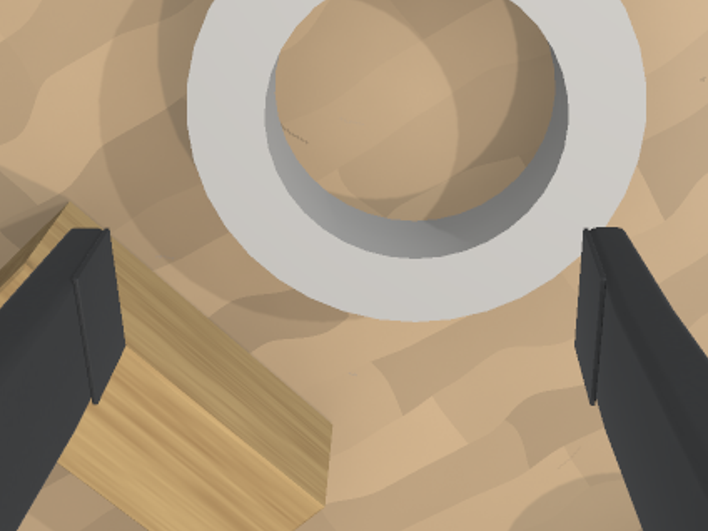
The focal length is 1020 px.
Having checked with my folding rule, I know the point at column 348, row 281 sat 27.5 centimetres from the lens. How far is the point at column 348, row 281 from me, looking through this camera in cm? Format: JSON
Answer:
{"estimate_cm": 27.5}
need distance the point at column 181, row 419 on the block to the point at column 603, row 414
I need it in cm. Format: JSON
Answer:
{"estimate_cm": 16.4}
